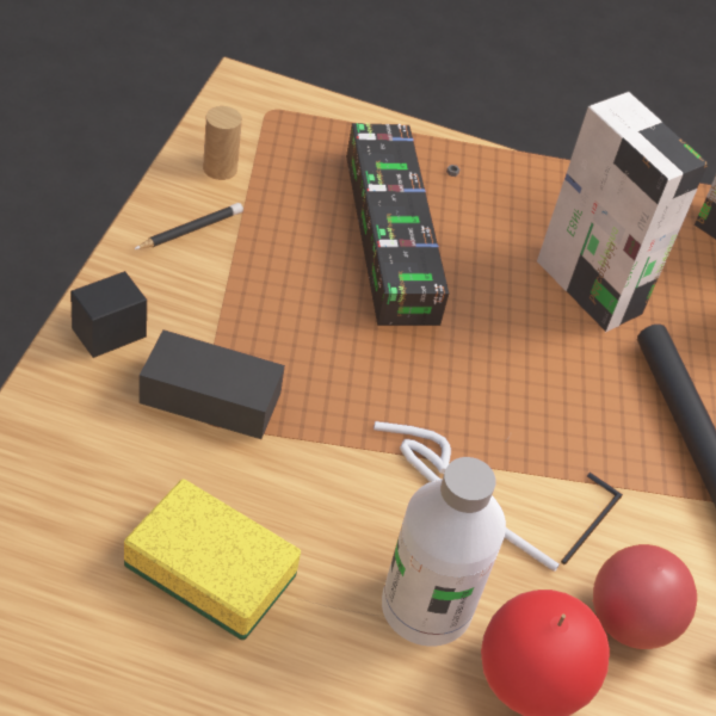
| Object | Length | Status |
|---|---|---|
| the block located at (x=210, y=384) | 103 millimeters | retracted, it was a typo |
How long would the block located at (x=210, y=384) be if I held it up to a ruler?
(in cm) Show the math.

Depth: about 90.9 cm
Endpoints: (145, 364), (275, 403)
Size in the image = sqrt((275 - 145)^2 + (403 - 364)^2) = 136 px
Focal length: about 1330 px
Actual size = depth * size in the image / focal length = 90.9 * 136 / 1330 = 9.3 cm
